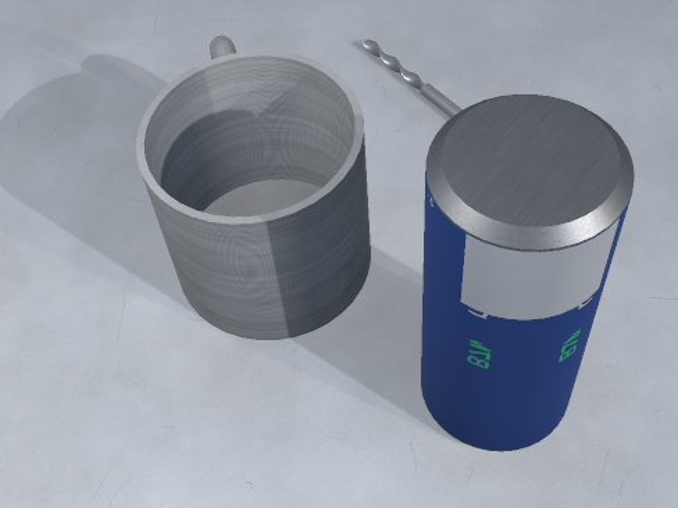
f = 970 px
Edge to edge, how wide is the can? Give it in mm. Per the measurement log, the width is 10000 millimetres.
10000 millimetres can't be right. It looks like about 50 millimetres.

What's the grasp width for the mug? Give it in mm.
about 77 millimetres

